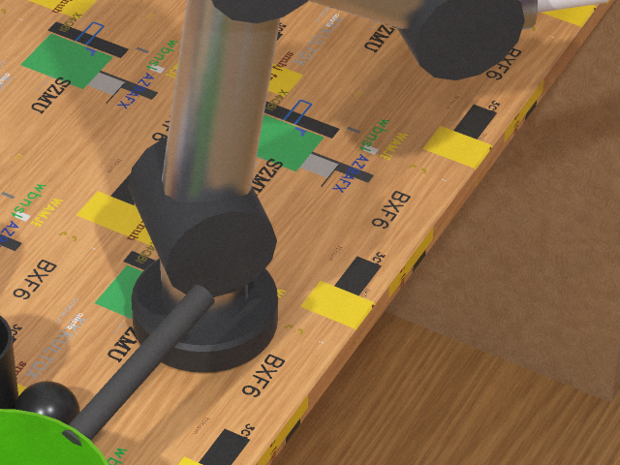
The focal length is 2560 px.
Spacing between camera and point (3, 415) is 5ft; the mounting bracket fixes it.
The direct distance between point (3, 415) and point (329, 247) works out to 1ft.
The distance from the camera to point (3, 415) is 5ft.
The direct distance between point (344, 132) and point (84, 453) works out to 1.3ft.
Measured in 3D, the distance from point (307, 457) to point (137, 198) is 2.6ft.
